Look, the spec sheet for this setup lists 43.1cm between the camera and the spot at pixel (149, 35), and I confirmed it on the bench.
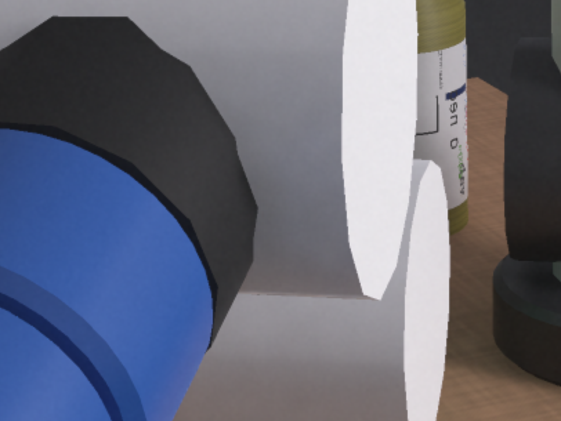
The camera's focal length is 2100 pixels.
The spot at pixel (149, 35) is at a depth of 43.1cm.
